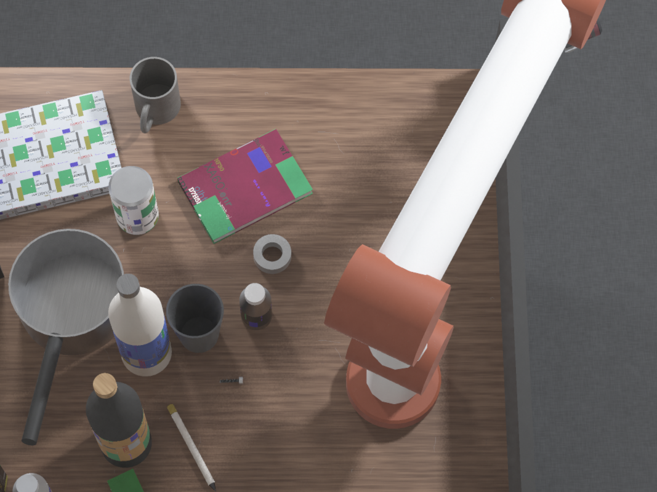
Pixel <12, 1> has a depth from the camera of 12.4ft.
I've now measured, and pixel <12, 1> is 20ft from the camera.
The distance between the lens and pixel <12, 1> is 20ft.
